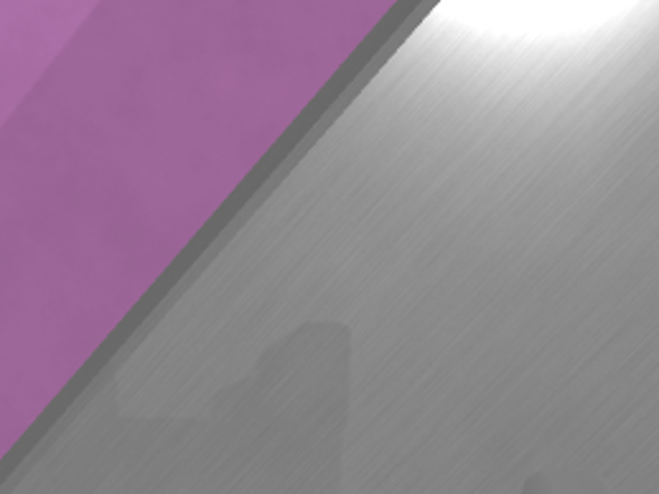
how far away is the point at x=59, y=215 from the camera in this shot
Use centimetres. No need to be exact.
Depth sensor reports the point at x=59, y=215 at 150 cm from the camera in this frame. 150 cm
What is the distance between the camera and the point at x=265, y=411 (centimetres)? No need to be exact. 28 cm
